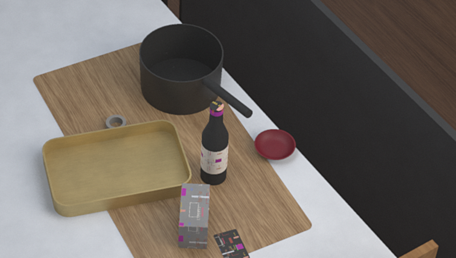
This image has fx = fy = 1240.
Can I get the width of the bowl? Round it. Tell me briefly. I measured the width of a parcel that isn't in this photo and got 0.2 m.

Somewhere near 0.1 m.

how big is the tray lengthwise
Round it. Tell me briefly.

around 0.3 m

